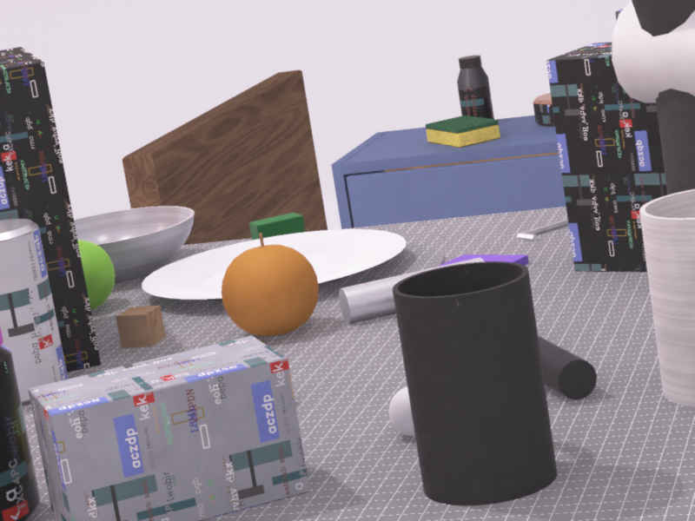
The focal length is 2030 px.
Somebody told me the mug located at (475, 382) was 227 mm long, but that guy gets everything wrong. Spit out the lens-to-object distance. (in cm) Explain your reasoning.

Actual span ≈ 13.4 cm
Opposite edges: (458, 264), (492, 503)
Span in the image = √((492 − 458)² + (503 − 264)²) = 241 px
Distance from the camera = focal length × actual span ÷ span in the image = 2030 × 13.4 ÷ 241 = 112.9 cm
